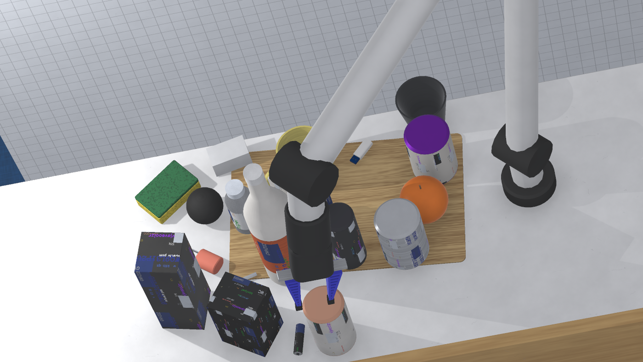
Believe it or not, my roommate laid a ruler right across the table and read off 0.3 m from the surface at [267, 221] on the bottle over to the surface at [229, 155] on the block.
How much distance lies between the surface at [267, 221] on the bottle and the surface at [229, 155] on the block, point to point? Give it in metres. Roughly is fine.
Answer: 0.3 m
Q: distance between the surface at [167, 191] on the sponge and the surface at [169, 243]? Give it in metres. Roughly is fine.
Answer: ~0.3 m
